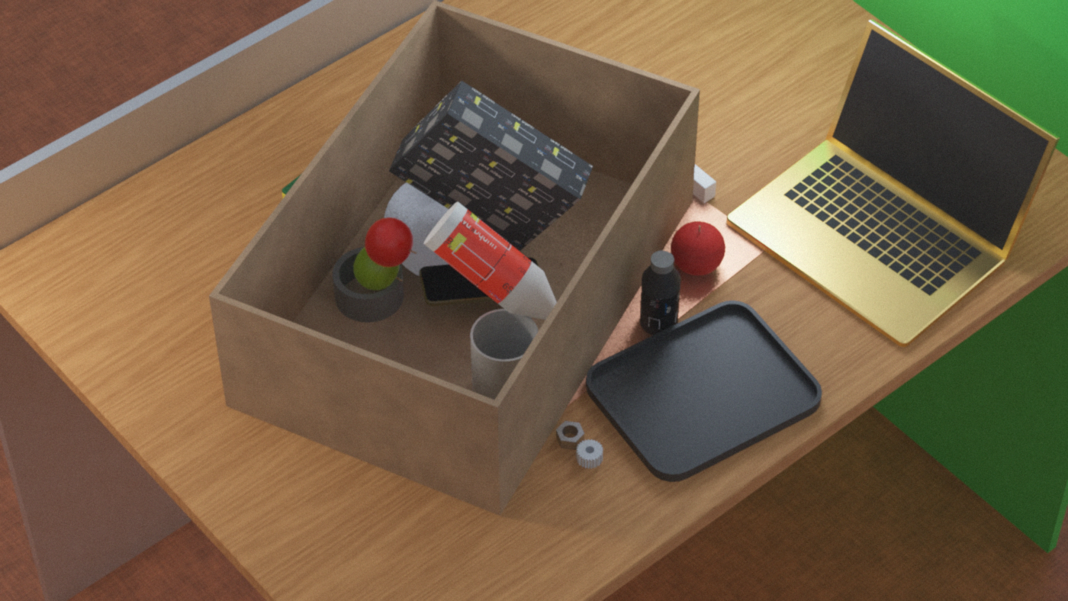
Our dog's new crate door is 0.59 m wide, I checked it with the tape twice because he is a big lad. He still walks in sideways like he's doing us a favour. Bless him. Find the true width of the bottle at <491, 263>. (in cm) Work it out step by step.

Depth ~ 311.2 cm
Edges: (478, 287), (512, 245)
Size in the image = sqrt((512 - 478)**2 + (287 - 245)**2) = 54 px
Focal length ~ 2460 px
Real size = depth * size in the image / focal length = 311.2 * 54 / 2460 = 6.8 cm
